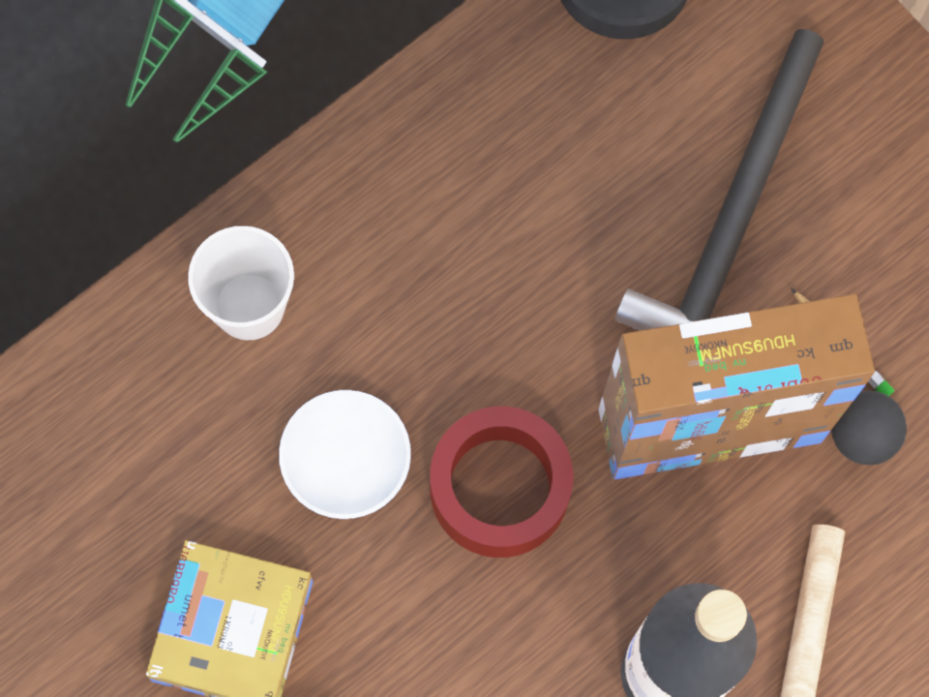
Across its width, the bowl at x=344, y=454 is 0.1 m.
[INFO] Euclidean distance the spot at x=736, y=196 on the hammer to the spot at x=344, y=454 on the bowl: 0.4 m.
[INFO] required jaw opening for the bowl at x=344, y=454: 0.1 m.
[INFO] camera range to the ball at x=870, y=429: 1.7 m.
